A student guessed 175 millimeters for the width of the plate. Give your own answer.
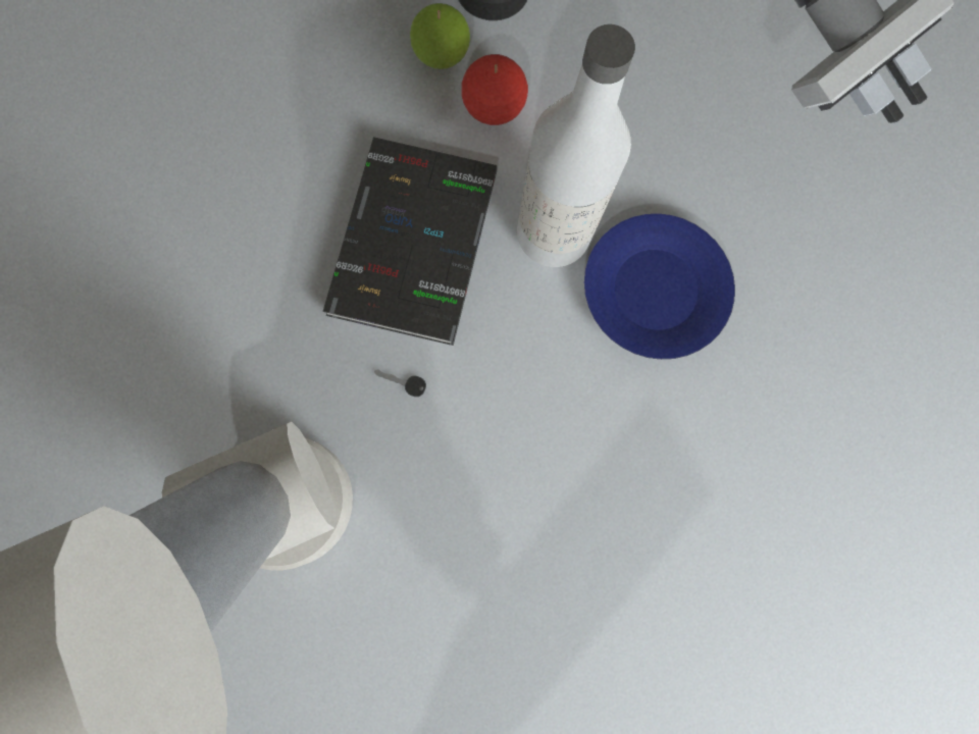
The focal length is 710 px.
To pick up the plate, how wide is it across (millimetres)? 150 millimeters
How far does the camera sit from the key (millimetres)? 691 millimeters
